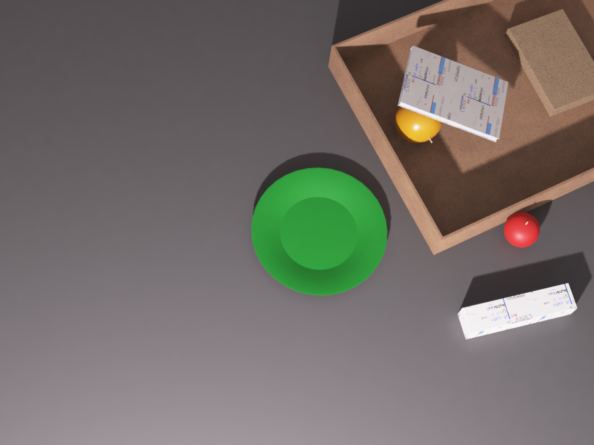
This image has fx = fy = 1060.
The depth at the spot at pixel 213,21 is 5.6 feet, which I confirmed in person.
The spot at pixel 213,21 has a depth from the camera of 5.6 feet.
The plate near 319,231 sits 5.2 feet from the camera.
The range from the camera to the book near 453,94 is 5.3 feet.
